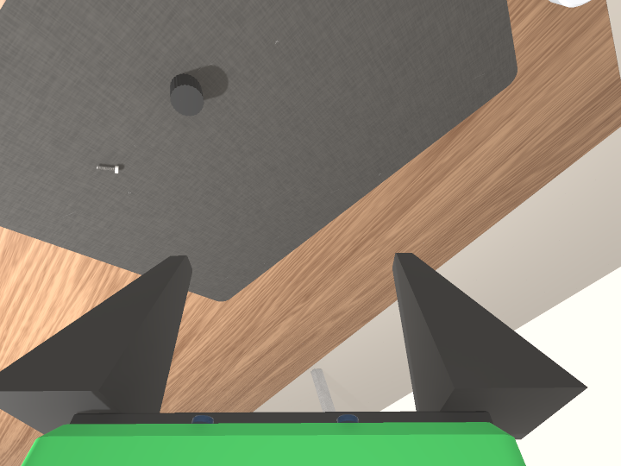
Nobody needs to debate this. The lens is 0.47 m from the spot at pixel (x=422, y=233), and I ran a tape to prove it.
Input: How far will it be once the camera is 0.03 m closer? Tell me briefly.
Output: Going by the figure you gave, it's 0.44 m.
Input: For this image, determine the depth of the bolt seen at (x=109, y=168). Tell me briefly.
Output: The depth is 0.261 m.
